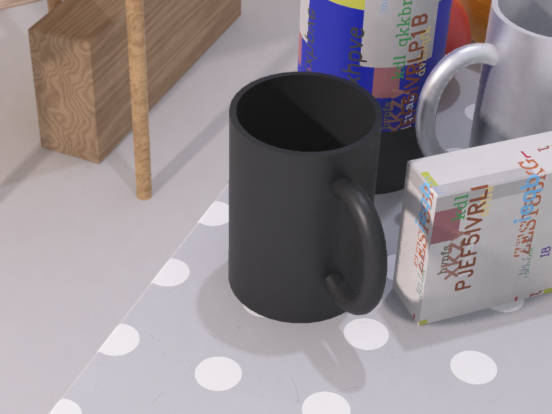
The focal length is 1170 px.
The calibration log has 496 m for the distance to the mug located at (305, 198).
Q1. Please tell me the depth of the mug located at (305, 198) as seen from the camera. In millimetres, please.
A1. 496 m can't be right. It looks like about 496 mm.

